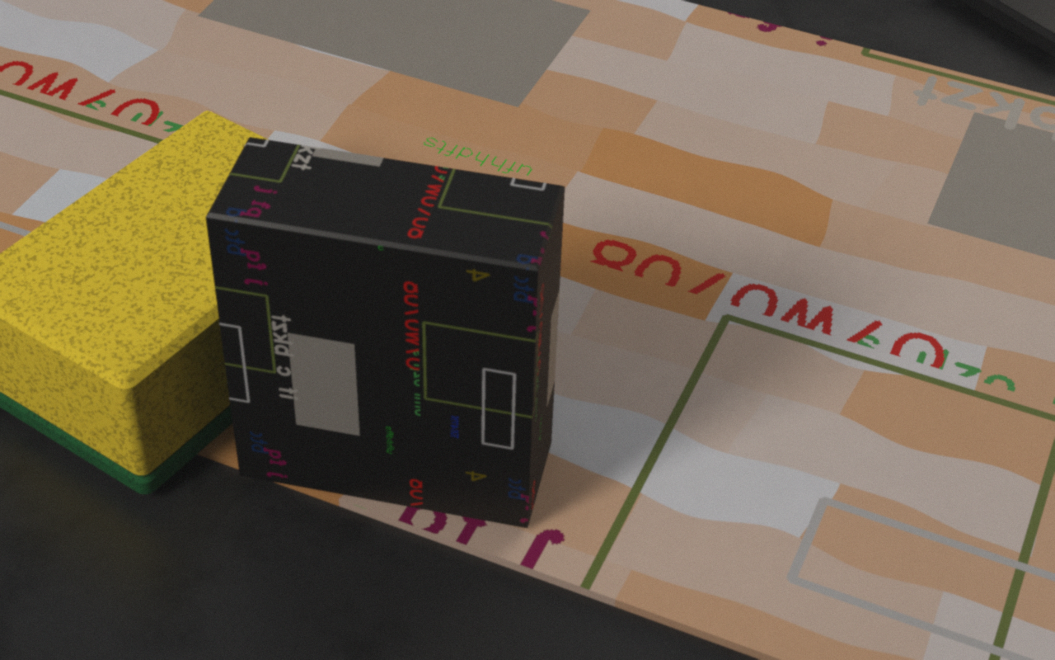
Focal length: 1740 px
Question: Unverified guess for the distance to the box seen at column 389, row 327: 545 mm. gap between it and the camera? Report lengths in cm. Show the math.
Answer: True span ≈ 8.0 cm
Endpoints: (216, 305), (555, 358)
Span in pixels = √((555 − 216)² + (358 − 305)²) = 343 px
Distance from the camera = focal length × true span / span in pixels = 1740 × 8.0 / 343 = 40.6 cm
